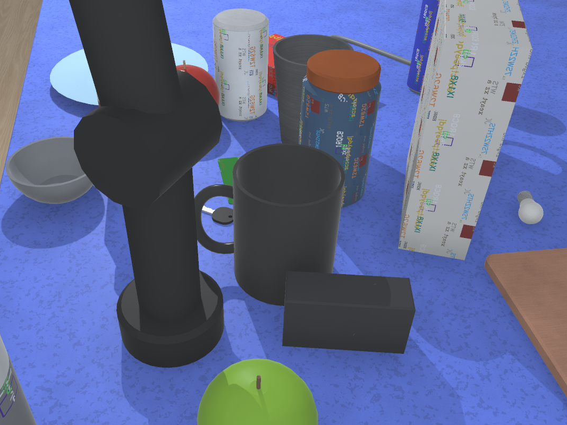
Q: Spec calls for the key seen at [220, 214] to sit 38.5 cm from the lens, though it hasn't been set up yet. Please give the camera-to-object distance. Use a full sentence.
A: Seen from the camera, the key seen at [220, 214] lies at a depth of 57 cm.
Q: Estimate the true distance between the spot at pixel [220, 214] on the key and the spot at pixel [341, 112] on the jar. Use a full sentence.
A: A straight line from the spot at pixel [220, 214] on the key to the spot at pixel [341, 112] on the jar would be 15.6 cm long.
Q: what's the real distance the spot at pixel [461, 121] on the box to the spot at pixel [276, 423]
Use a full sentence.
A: Taking depth into account, the spot at pixel [461, 121] on the box and the spot at pixel [276, 423] are 27.1 cm apart.
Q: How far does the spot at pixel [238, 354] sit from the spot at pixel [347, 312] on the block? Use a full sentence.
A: The segment joining the spot at pixel [347, 312] on the block and the spot at pixel [238, 354] has a length of 9.2 cm.
